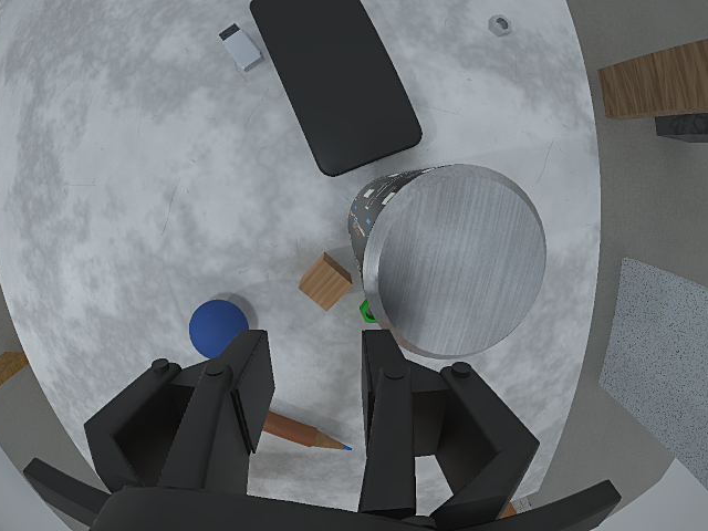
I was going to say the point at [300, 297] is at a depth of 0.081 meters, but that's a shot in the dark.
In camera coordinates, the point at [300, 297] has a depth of 0.219 meters.
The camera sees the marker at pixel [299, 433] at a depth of 0.233 meters.
